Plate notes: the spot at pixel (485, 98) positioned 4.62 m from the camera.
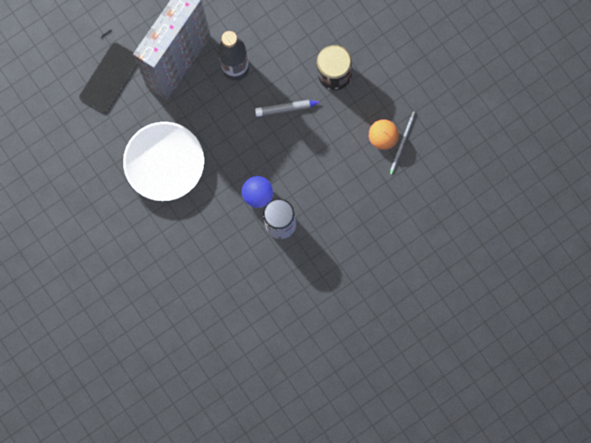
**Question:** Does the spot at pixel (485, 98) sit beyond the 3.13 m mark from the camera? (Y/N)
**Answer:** Y.

